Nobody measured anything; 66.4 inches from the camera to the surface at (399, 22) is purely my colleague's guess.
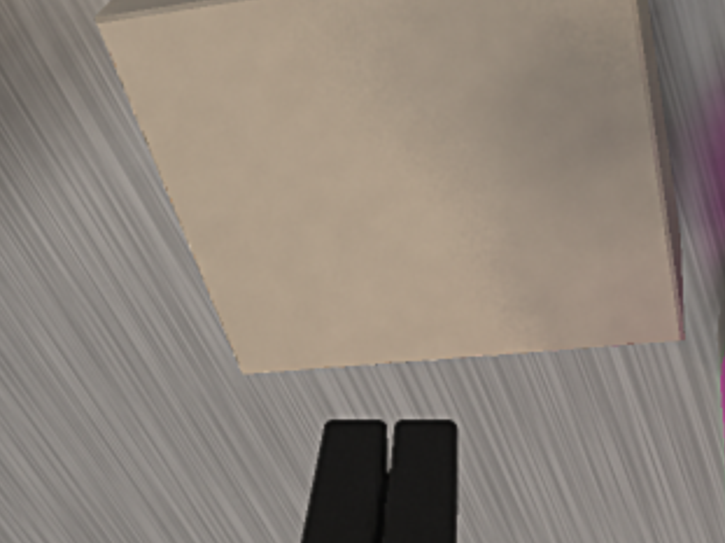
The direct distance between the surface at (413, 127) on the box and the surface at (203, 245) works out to 1.9 inches.
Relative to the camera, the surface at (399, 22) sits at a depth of 7.1 inches.
